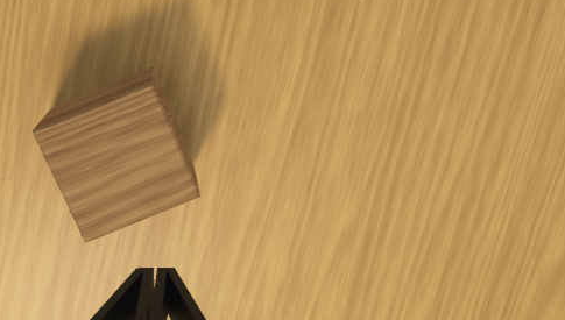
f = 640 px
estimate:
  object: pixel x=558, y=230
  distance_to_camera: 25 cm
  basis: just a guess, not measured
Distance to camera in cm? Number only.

33

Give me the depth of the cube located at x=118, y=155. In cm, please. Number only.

23

